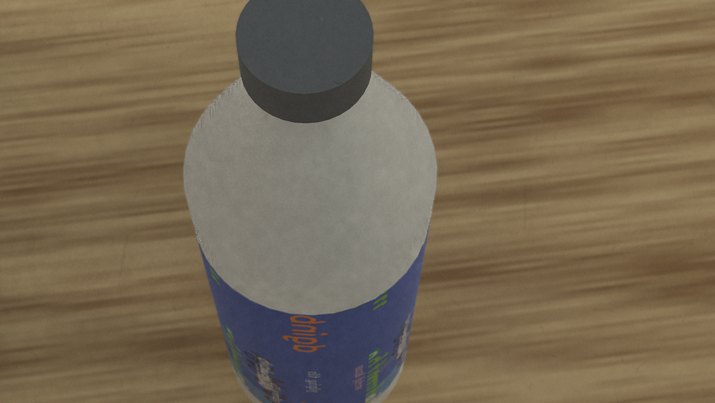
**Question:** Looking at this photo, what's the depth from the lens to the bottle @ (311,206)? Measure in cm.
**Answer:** 28.3 cm

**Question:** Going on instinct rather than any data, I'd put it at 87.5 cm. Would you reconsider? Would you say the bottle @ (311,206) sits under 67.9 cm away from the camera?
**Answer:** yes

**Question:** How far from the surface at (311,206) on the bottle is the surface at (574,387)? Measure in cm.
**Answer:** 19.9 cm

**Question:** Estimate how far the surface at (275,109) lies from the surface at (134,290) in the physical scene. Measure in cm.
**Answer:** 21.9 cm

